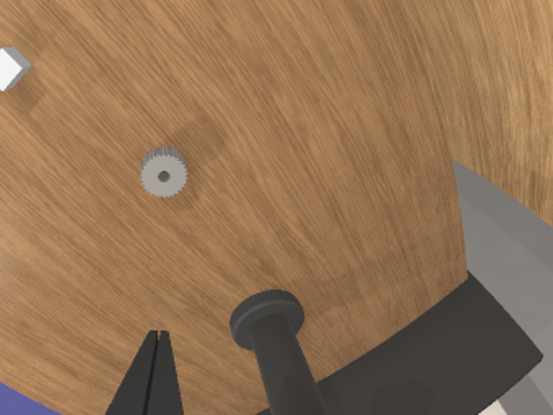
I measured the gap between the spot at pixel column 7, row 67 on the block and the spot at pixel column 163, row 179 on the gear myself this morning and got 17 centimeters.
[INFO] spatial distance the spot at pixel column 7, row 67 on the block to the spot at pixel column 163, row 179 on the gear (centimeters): 17
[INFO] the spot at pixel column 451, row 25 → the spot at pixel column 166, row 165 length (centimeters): 57.3
